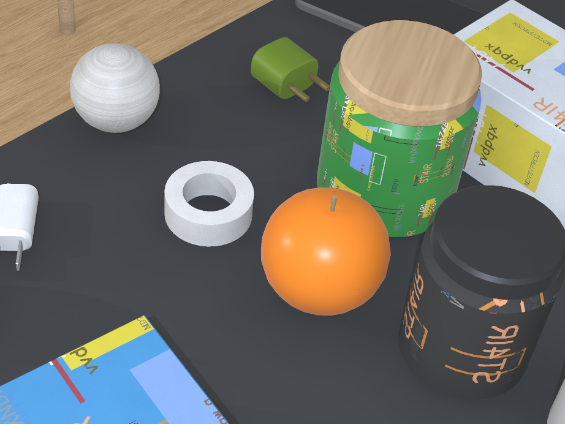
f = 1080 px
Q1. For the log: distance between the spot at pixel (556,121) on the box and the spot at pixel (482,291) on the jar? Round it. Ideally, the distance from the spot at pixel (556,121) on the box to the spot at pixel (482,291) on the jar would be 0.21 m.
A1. 0.16 m

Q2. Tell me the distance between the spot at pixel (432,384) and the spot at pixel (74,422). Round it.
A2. 0.2 m

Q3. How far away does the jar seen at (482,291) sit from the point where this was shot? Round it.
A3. 0.52 m

